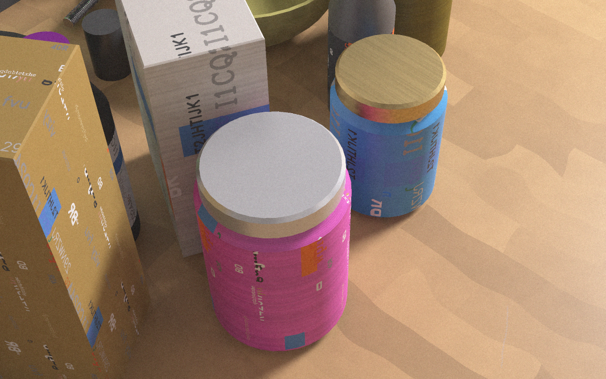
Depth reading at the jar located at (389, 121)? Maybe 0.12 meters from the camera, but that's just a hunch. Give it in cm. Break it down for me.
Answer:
Actual size: about 6.7 cm
Edges: (330, 125), (443, 126)
Apparent size = sqrt((443 - 330)^2 + (126 - 125)^2) = 113 px
Focal length: about 850 px
Distance from the camera = focal length * actual size / apparent size = 850 * 6.7 / 113 = 50.4 cm
